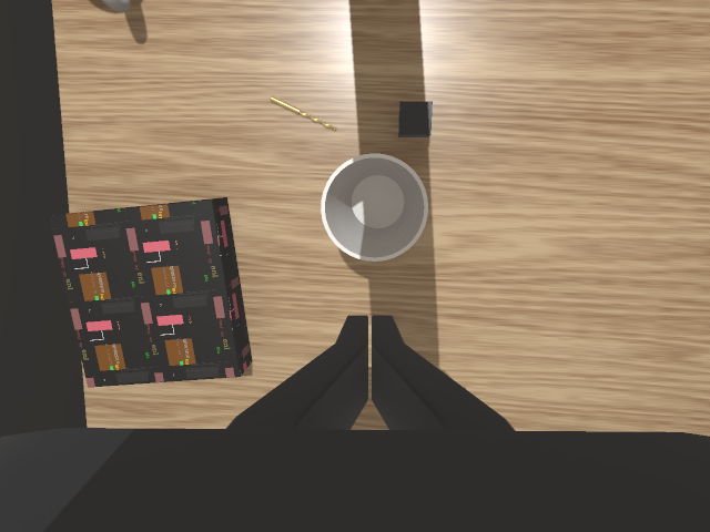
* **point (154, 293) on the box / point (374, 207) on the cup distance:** 0.22 m
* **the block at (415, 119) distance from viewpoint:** 0.39 m
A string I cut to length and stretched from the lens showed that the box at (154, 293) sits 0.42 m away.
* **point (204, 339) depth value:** 0.42 m
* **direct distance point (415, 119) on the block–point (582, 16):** 0.17 m
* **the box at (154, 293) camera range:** 0.42 m
